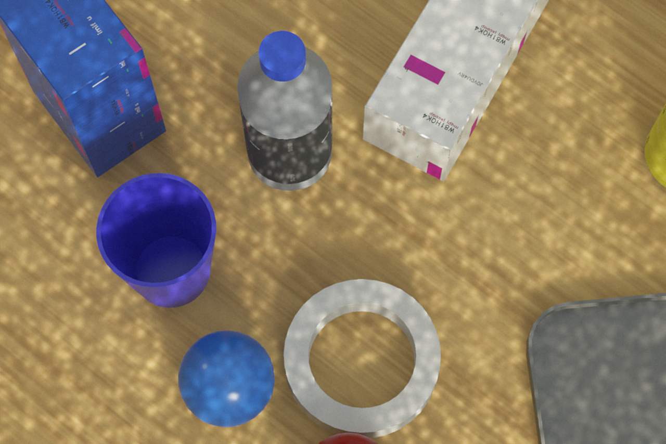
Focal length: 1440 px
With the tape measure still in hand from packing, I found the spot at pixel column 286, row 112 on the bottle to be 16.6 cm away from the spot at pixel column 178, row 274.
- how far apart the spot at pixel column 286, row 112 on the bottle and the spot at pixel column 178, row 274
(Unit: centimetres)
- I'll go with the given 16.6 cm.
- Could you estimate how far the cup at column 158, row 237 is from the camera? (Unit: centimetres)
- Depth: 103.1 cm.
